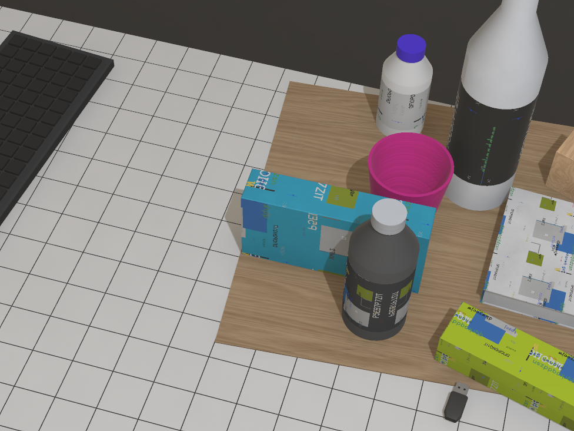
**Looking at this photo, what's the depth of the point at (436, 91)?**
1634mm

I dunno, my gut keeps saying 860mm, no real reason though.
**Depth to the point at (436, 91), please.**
1634mm

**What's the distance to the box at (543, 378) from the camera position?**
931mm

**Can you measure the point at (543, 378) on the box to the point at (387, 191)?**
225mm

